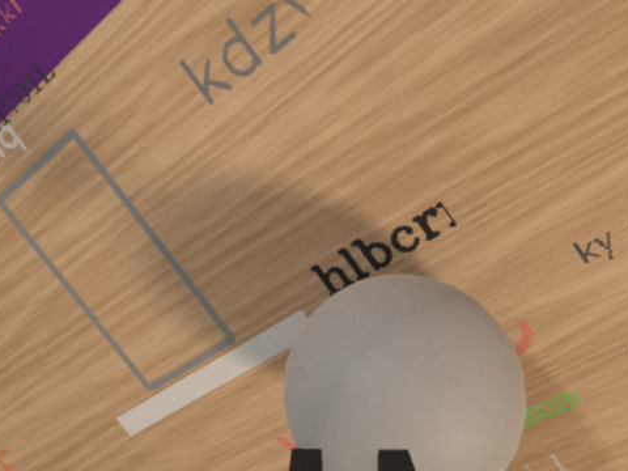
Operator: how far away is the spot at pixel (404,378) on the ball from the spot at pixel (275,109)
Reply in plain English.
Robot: The distance from the spot at pixel (404,378) on the ball to the spot at pixel (275,109) is 93 mm.
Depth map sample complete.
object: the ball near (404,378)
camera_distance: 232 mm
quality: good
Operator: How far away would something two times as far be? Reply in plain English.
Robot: Going by the figure you gave, it's 464 mm.
